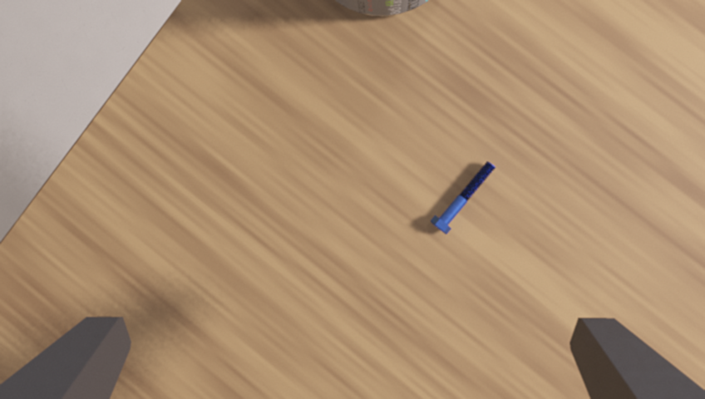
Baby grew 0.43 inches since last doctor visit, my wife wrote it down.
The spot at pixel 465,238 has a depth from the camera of 8 inches.
